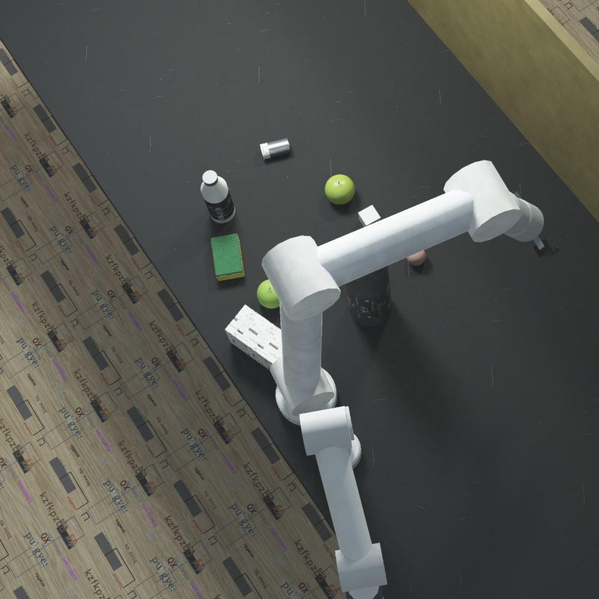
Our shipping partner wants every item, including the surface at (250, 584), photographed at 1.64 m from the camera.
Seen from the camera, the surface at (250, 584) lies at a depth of 3.22 m.
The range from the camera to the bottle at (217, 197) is 2.55 m.
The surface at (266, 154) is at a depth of 2.68 m.
